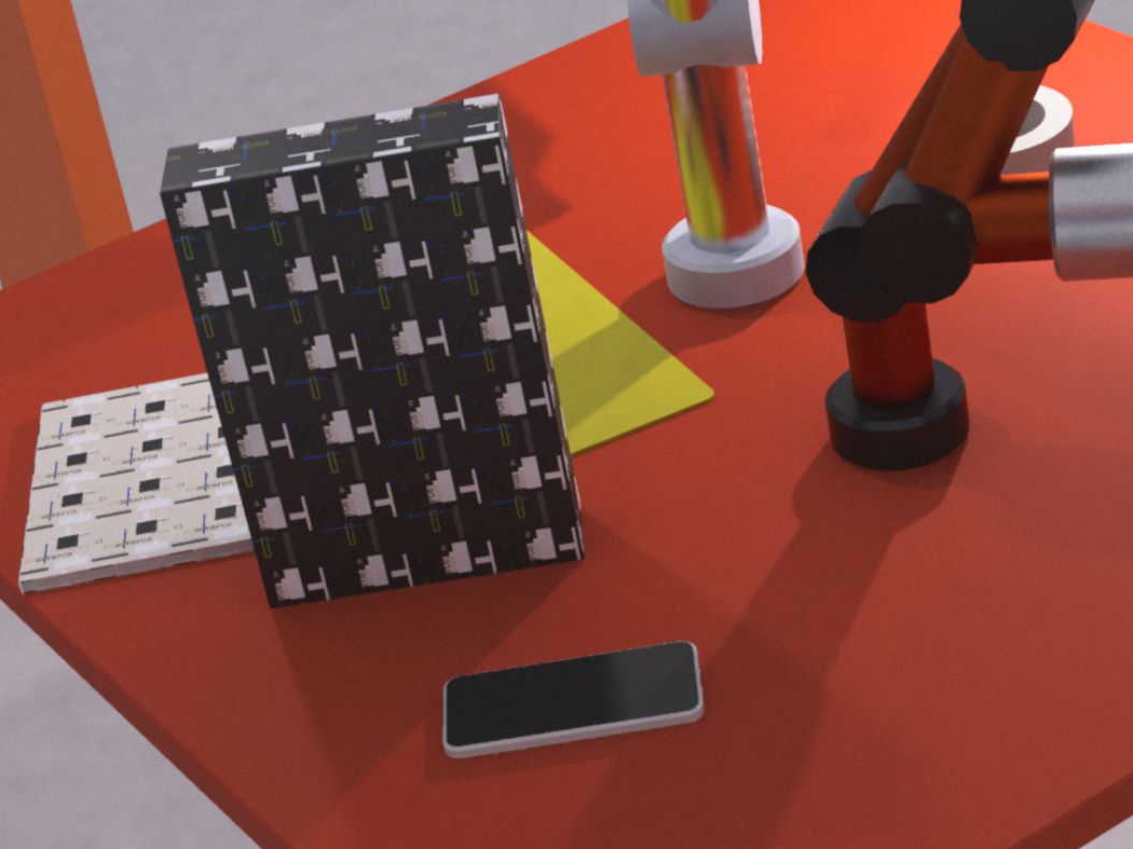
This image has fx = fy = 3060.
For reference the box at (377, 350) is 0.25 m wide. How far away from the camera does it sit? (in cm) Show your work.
Physical size = 25.0 cm (given)
Opposite edges: (211, 386), (543, 320)
Size in pixels = √((543 − 211)² + (386 − 320)²) = 338 px
Depth = focal length × physical size ÷ size in pixels = 3060 × 25.0 ÷ 338 = 226.3 cm
